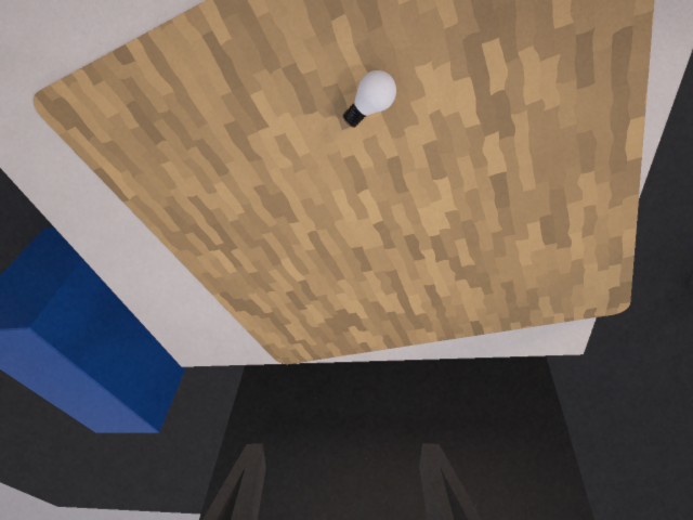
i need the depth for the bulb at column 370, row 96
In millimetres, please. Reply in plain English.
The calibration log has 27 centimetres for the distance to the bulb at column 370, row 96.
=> The camera sees the bulb at column 370, row 96 at a depth of 270 millimetres.
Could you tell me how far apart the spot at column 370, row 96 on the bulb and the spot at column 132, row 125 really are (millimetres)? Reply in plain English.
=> As the crow flies, the spot at column 370, row 96 on the bulb to the spot at column 132, row 125 is 199 millimetres.
